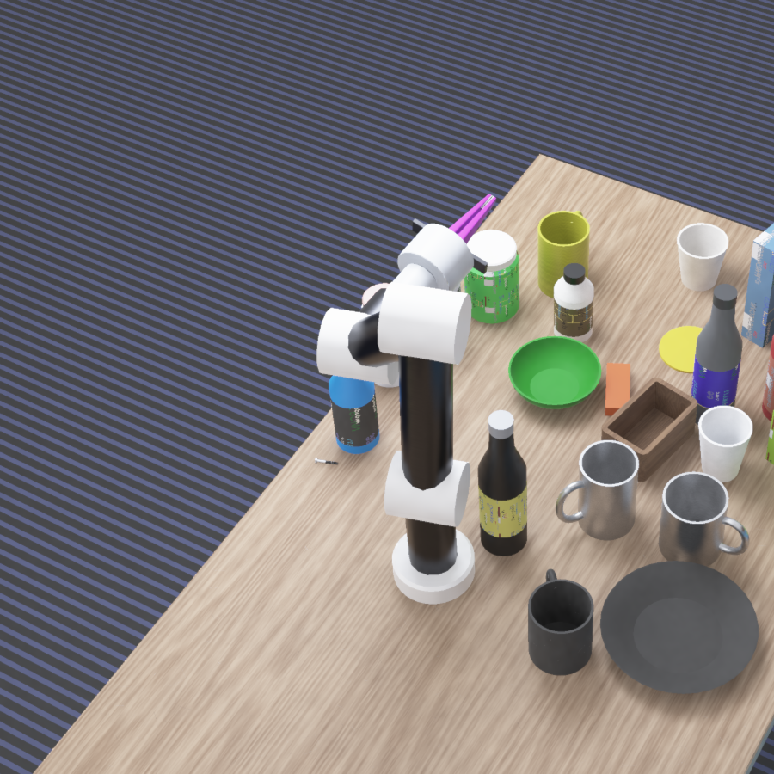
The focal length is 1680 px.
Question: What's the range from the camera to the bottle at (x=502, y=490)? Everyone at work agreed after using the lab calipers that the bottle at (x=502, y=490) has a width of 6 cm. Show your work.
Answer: True span = 6.0 cm (from the question)
Opposite edges: (478, 483), (526, 483)
Span in pixels = 526 - 478 = 48 px
Depth = focal length * true span / span in pixels = 1680 * 6.0 / 48 = 210.0 cm
